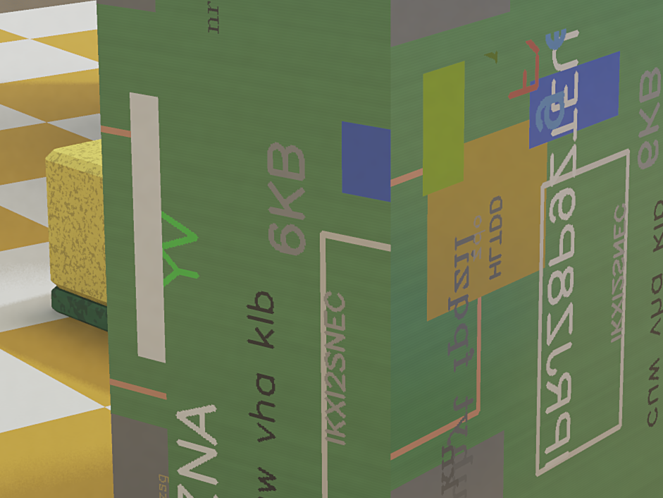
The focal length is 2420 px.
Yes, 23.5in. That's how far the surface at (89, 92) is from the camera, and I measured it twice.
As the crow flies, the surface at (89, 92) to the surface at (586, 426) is 12.1in.
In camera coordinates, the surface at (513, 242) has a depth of 11.4in.
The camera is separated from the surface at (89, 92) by 23.5in.
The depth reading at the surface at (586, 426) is 12.2in.
